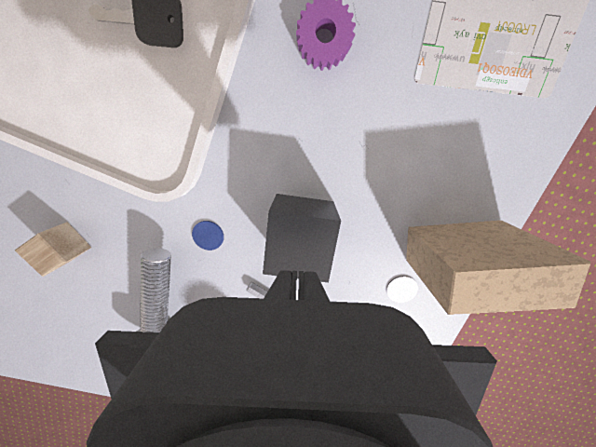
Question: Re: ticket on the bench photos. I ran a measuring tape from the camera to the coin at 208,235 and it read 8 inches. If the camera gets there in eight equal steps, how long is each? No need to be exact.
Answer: 1 inch.

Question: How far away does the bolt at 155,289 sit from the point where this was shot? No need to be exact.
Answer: 8 inches.

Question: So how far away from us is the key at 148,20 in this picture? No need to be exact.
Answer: 6 inches.

